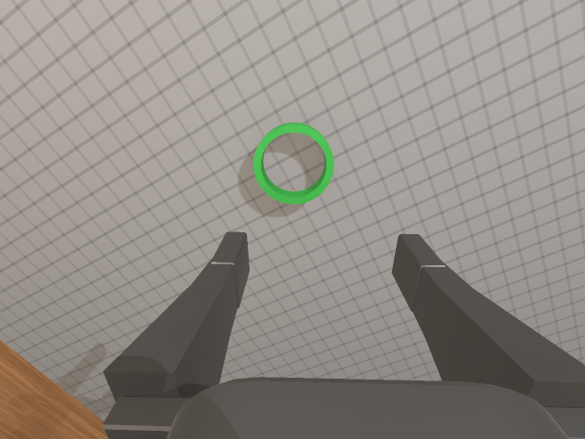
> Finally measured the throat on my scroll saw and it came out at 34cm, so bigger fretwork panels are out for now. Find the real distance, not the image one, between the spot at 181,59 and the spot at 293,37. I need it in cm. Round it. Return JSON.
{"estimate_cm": 12}
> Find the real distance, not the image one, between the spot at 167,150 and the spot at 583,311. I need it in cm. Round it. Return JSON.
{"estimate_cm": 65}
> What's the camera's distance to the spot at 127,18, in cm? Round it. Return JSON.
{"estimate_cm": 29}
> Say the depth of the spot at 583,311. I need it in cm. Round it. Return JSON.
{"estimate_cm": 43}
